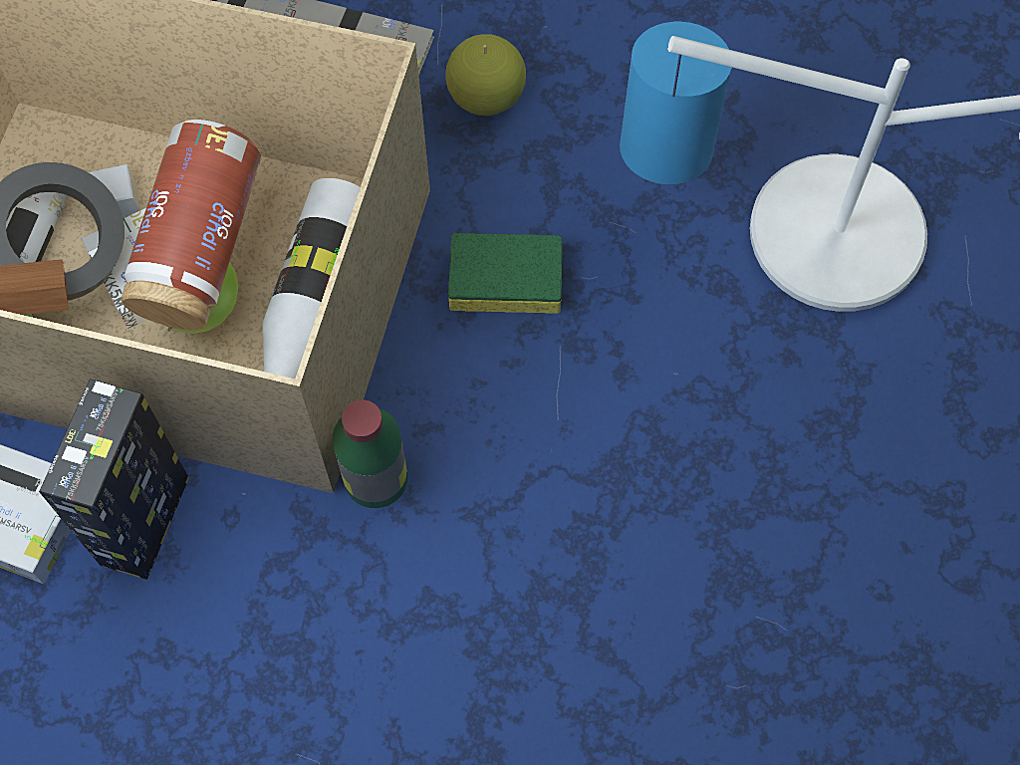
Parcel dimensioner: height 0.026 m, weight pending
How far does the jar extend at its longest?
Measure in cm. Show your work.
Depth ≈ 120.7 cm
Edges: (160, 322), (221, 125)
Apparent size = √((221 - 160)² + (322 - 125)²) = 206 px
Focal length ≈ 1540 px
Real size = depth × apparent size / focal length = 120.7 × 206 / 1540 = 16.1 cm
